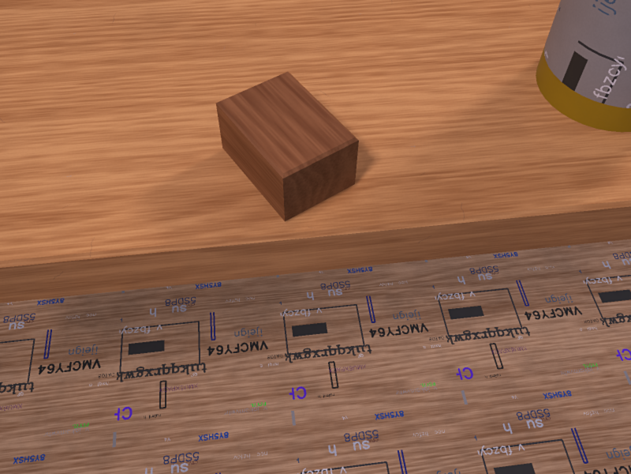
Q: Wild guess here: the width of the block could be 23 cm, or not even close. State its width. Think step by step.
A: Depth ≈ 27.7 cm
Opposite edges: (245, 90), (333, 194)
Size in pixels = √((333 - 245)² + (194 - 90)²) = 136 px
Focal length ≈ 640 px
True size = depth × size in pixels / focal length = 27.7 × 136 / 640 = 5.9 cm
